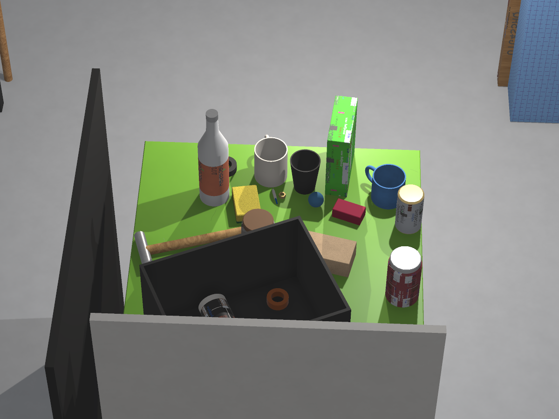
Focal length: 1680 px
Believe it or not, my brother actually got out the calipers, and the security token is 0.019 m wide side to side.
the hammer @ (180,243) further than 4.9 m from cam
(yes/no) no
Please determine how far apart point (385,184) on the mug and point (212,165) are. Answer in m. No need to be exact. About 0.5 m, straight-line.
